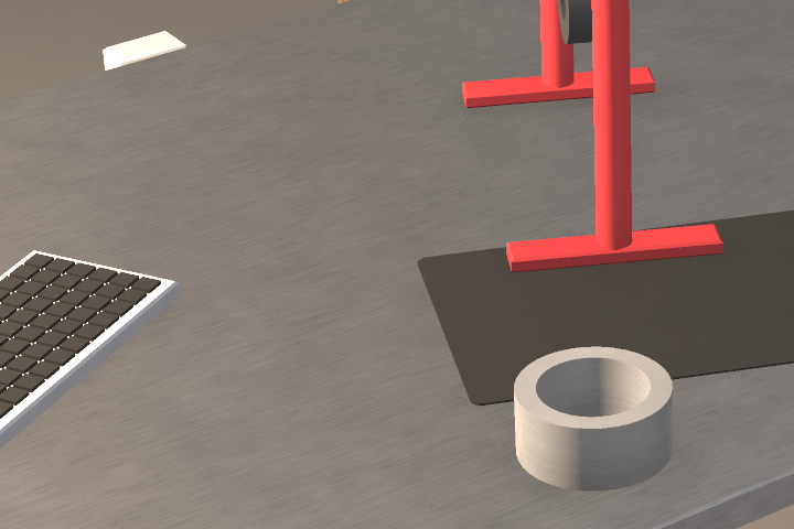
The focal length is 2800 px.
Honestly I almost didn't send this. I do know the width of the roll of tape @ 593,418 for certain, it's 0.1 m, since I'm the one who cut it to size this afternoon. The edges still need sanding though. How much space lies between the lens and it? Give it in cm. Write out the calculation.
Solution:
Physical span ~ 10.0 cm (given)
Edge pixels: (515, 419), (672, 419)
Span in the image = 672 - 515 = 157 px
Distance from the camera = focal length * physical span / span in the image = 2800 * 10.0 / 157 = 178.3 cm
